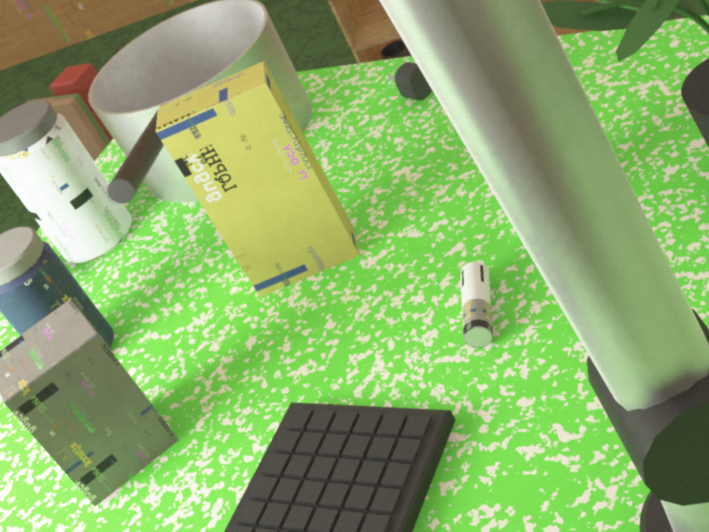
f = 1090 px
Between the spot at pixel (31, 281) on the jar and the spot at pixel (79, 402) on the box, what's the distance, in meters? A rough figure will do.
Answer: 0.15
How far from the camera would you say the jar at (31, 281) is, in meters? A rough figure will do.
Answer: 0.87
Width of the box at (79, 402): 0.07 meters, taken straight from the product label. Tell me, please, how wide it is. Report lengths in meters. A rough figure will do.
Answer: 0.07
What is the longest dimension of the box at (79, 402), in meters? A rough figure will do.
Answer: 0.12
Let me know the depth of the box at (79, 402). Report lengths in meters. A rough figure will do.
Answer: 0.71
